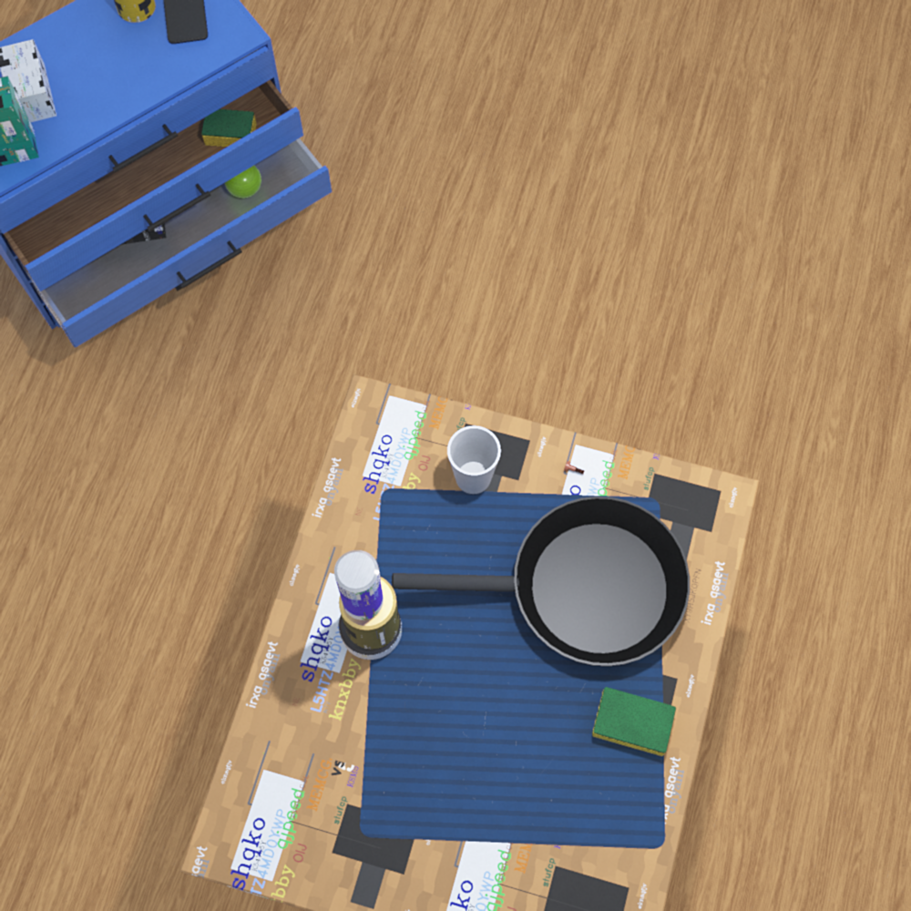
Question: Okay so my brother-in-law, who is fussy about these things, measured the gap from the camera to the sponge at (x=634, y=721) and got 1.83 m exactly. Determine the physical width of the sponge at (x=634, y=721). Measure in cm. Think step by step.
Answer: Distance ≈ 183.0 cm (given)
Endpoints: (627, 745), (641, 697)
Span in pixels = √((641 − 627)² + (745 − 697)²) = 50 px
Focal length ≈ 1380 px
Physical span = distance × span in pixels / focal length = 183.0 × 50 / 1380 = 6.6 cm
